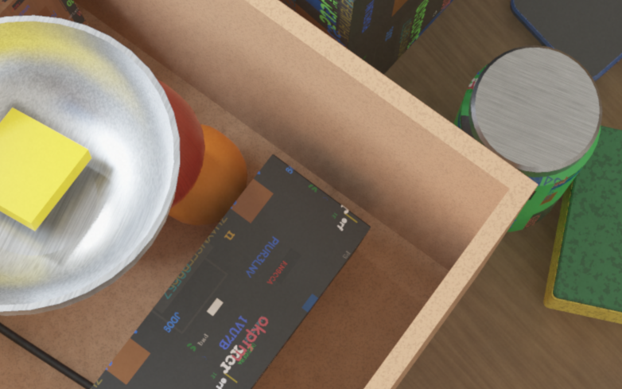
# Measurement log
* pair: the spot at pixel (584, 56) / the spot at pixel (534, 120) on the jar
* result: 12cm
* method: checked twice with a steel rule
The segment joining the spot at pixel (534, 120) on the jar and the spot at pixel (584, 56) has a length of 12cm.
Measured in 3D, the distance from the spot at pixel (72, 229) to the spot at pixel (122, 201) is 2.1cm.
